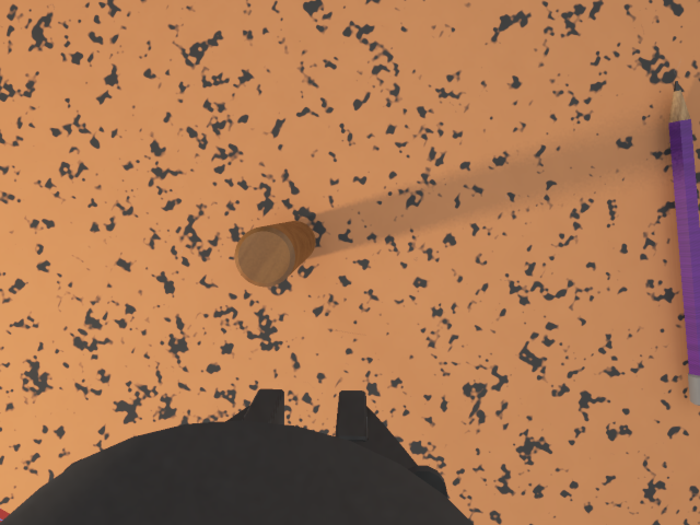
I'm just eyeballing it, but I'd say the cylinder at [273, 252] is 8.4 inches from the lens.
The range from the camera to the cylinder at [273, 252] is 6.5 inches.
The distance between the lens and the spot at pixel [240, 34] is 9.4 inches.
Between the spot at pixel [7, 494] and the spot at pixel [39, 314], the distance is 3.6 inches.
